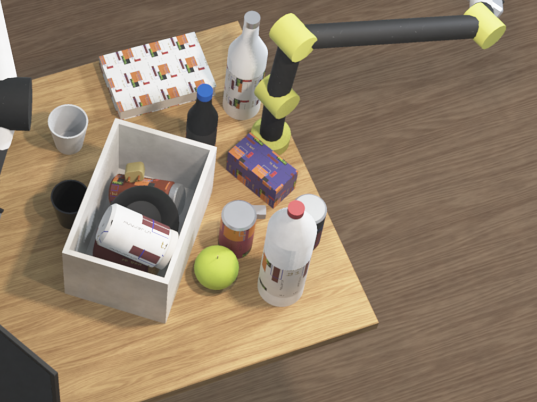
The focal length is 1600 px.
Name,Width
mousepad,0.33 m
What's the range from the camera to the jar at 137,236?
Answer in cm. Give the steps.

Real span ≈ 14.3 cm
Edges: (100, 221), (173, 252)
Apparent span = √((173 - 100)² + (252 - 221)²) = 79 px
Distance from the camera = focal length · real span / apparent span = 1600 · 14.3 / 79 = 289.6 cm
